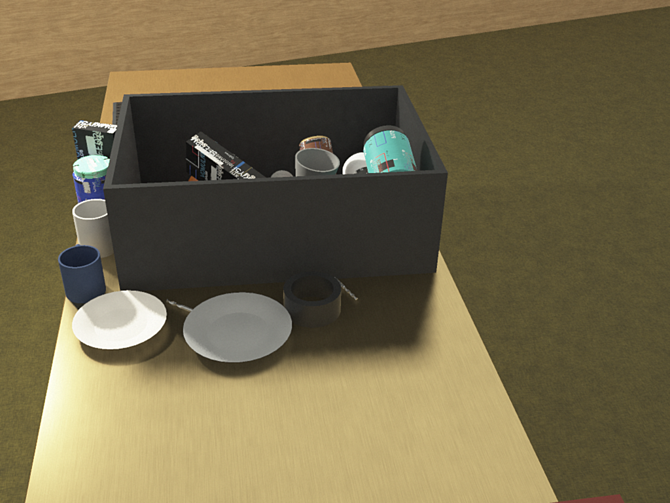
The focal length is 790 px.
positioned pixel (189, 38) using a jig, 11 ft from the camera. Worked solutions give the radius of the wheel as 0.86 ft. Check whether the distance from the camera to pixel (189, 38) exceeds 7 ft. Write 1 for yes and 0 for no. 1
